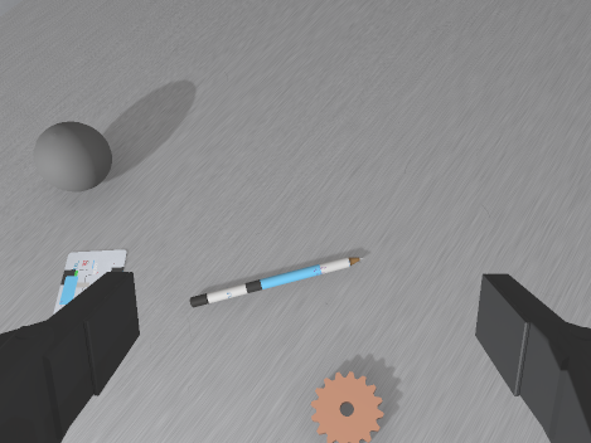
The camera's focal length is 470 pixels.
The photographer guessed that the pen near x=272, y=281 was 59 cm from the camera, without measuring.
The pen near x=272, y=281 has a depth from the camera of 38.7 cm.
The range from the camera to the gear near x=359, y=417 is 32.9 cm.
